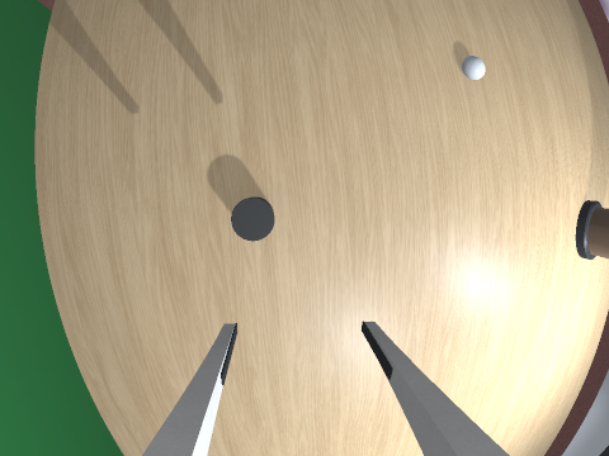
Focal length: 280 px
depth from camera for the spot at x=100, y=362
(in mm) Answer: 223 mm.
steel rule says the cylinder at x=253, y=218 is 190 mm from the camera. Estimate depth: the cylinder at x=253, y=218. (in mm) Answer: 190 mm.
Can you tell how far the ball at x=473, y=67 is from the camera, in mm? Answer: 212 mm.
